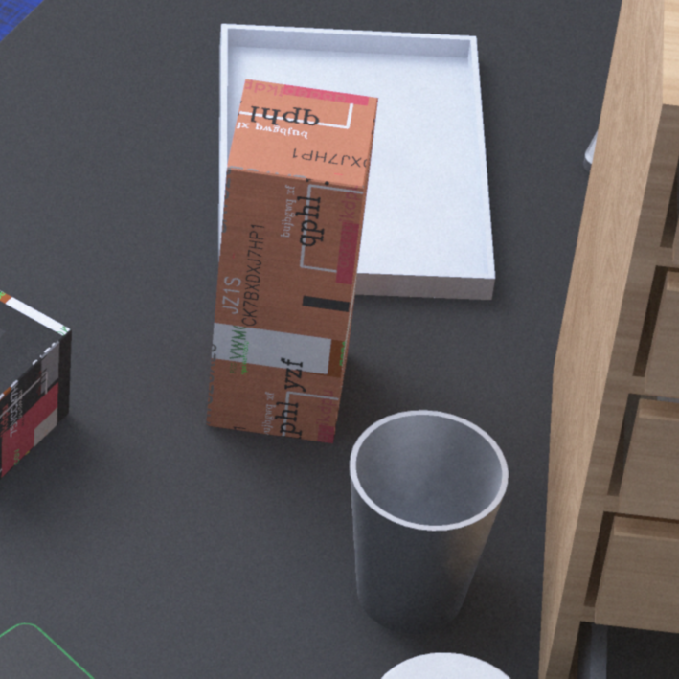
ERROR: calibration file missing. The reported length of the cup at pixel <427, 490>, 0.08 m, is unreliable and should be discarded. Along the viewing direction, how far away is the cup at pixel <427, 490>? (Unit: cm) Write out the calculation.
Physical span ≈ 11.9 cm
Edge pixels: (428, 411), (428, 631)
Span in the image = 631 − 411 = 220 px
Focal length ≈ 3270 px
Depth = focal length × physical span / span in the image = 3270 × 11.9 / 220 = 176.9 cm
